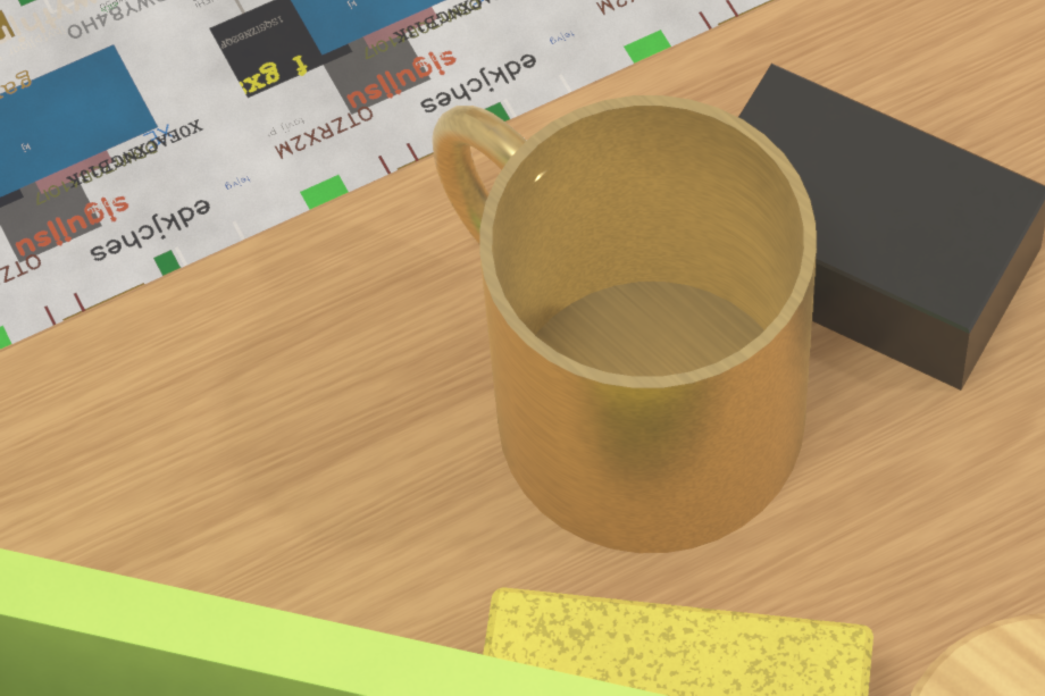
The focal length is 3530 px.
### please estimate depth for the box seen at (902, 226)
0.923 meters

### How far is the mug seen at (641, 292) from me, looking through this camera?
0.95 meters

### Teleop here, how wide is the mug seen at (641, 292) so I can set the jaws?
0.078 meters

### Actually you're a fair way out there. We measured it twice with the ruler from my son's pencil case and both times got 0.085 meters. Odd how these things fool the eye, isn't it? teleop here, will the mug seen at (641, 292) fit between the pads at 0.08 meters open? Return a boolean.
false

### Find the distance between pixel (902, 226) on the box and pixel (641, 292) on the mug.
0.081 meters

